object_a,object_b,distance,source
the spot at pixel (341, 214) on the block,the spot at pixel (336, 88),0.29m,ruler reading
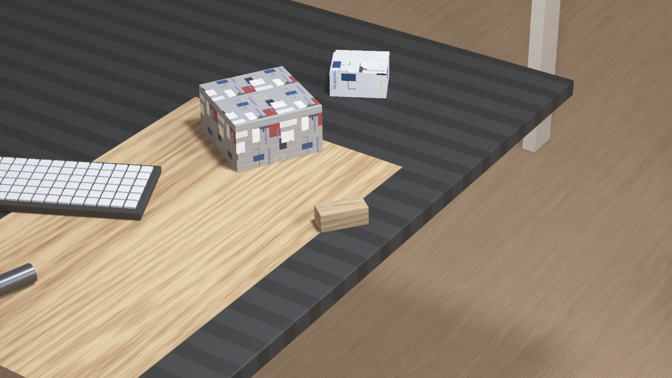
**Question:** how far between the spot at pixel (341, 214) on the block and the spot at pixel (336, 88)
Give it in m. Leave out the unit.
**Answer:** 0.29

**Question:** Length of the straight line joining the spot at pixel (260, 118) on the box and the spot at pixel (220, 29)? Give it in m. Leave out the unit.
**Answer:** 0.36

